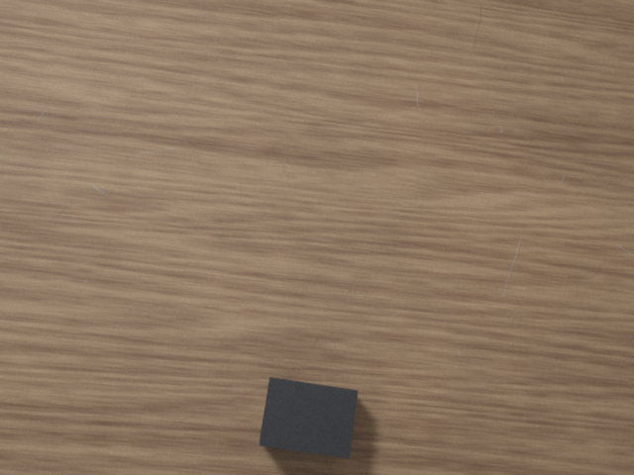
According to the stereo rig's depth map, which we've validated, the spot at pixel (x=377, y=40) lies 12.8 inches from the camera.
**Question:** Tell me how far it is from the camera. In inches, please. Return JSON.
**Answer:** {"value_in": 12.8}

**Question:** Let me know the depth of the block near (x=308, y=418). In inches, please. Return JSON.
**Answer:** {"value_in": 10.1}

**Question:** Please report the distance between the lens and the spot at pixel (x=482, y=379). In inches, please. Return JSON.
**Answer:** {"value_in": 11.4}

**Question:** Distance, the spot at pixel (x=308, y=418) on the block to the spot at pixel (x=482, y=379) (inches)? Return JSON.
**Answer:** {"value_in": 3.6}

